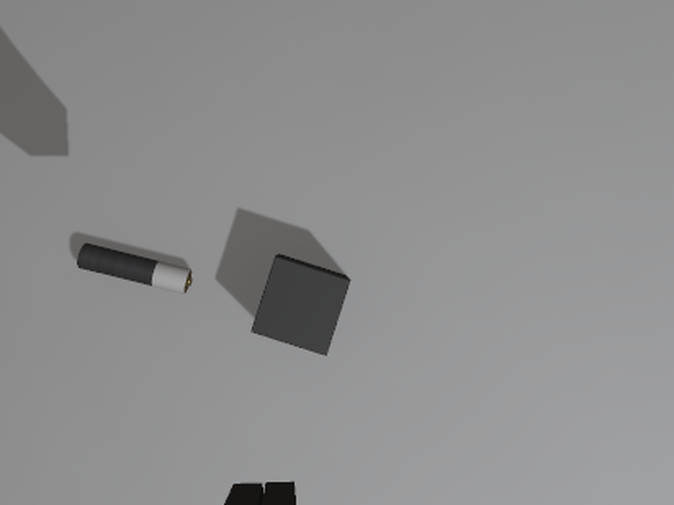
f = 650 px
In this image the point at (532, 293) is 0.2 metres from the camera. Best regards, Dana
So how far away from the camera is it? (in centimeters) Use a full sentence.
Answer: The camera sees the point at (532, 293) at a depth of 20 cm.
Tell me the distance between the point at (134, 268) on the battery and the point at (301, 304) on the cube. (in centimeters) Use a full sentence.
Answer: In the real scene, the point at (134, 268) on the battery and the point at (301, 304) on the cube are separated by 5.1 cm, point to point.
